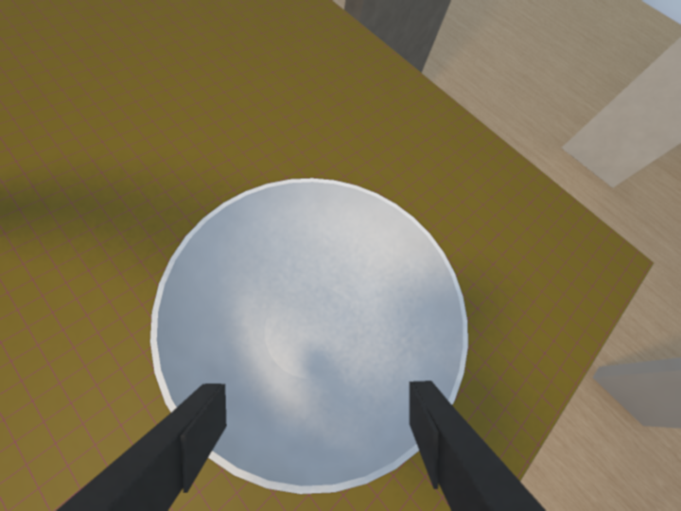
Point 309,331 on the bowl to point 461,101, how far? 81.6 inches
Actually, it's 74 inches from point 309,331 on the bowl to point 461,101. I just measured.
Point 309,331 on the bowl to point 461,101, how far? 74 inches
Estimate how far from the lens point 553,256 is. 11.9 inches
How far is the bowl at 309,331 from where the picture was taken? 9.2 inches
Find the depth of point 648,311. 52.4 inches
